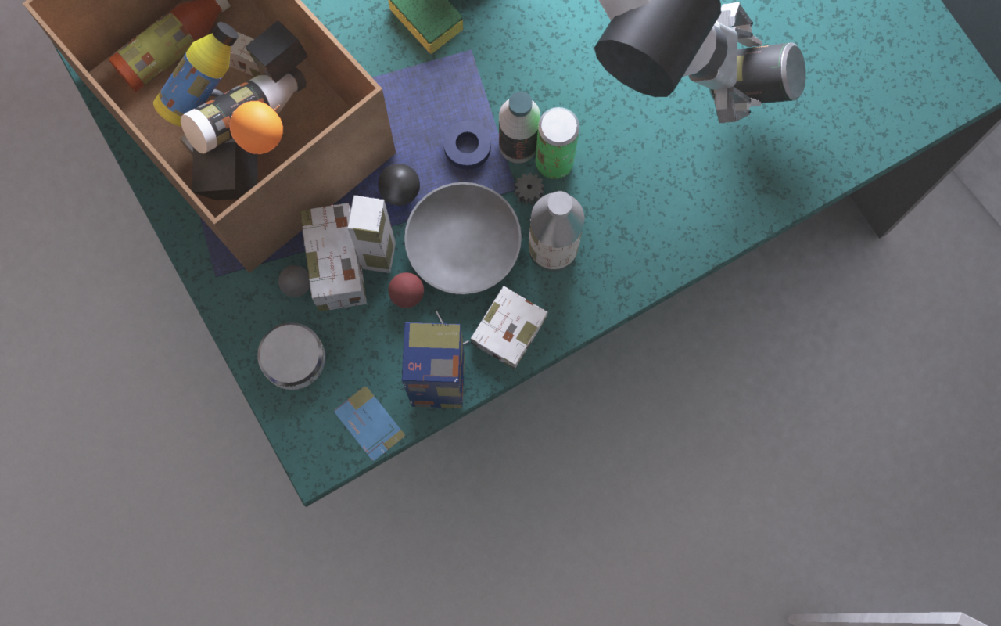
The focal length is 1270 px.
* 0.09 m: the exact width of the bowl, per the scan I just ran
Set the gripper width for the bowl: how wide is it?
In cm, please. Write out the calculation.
True size = 9.0 cm, as given
Answer: 9.0 cm
